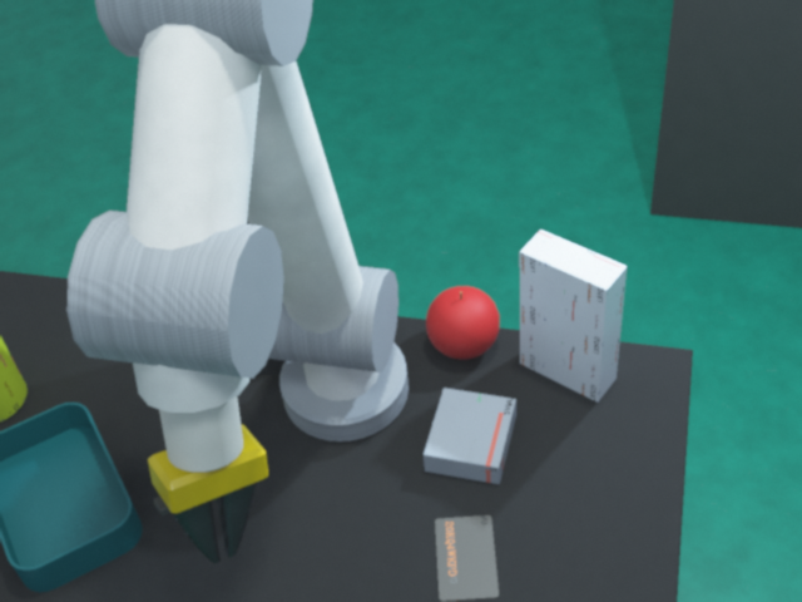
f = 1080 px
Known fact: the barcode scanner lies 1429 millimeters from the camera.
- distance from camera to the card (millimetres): 1001
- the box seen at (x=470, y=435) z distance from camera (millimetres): 1063
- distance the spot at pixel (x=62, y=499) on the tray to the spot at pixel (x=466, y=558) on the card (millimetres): 412
